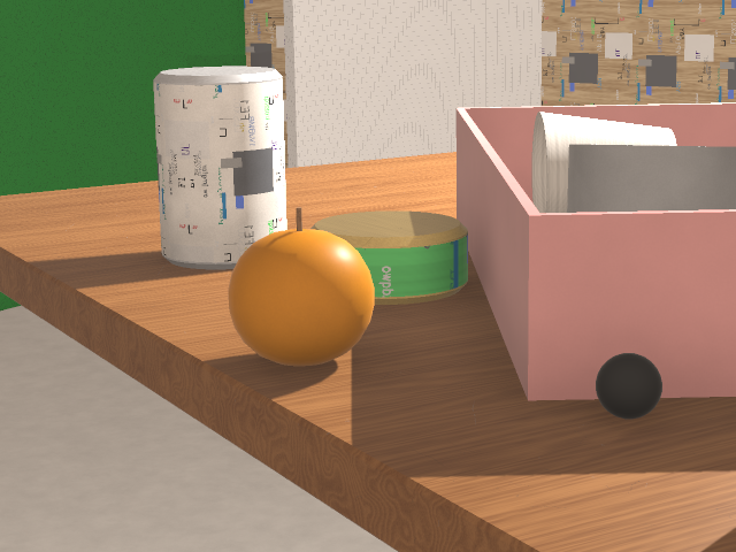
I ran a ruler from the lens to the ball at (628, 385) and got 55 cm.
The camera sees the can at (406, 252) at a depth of 74.1 cm.
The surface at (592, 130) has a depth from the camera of 87.1 cm.
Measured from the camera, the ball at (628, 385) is 55 cm away.
